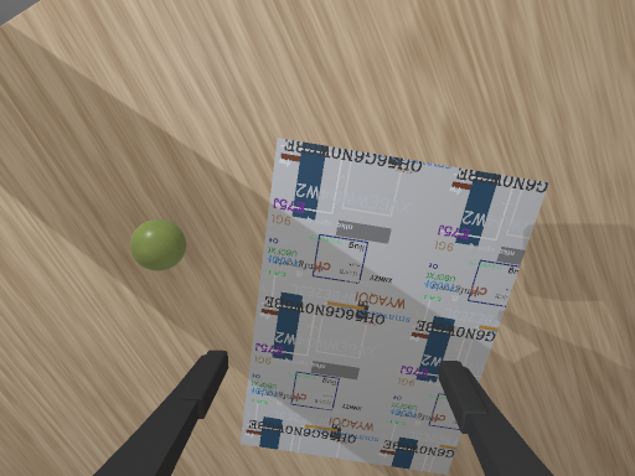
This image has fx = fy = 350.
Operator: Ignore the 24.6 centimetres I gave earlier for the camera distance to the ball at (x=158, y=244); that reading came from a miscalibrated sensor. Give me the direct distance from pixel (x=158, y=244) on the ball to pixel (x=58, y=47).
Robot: 15.8 centimetres
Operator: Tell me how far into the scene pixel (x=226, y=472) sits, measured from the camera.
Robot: 36.3 centimetres
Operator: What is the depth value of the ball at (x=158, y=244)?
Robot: 25.4 centimetres
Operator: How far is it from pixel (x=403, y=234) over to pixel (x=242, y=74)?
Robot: 17.2 centimetres
